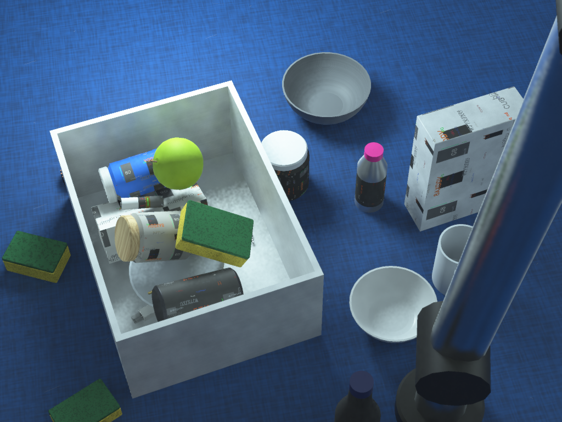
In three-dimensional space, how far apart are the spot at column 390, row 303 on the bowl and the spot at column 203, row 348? 1 foot.
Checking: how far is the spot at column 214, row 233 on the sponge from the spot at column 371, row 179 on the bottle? 0.9 feet.
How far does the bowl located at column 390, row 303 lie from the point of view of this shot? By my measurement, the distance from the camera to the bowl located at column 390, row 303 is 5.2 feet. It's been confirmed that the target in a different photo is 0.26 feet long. 5.2 feet.
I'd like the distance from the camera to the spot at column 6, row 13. 6.5 feet.
